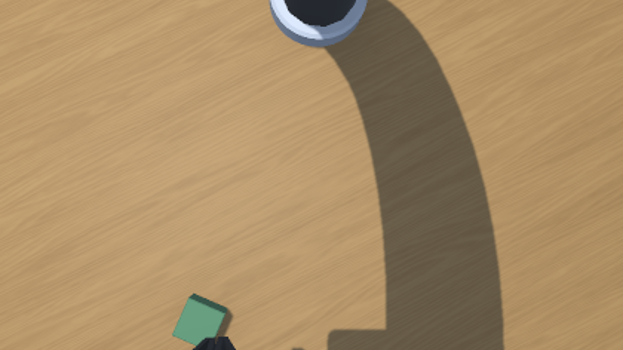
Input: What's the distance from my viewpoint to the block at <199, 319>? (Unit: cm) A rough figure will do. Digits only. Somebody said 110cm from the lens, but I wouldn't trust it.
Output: 38
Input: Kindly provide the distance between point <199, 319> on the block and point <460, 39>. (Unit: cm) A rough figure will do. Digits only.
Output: 35
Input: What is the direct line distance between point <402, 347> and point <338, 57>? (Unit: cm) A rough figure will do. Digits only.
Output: 27
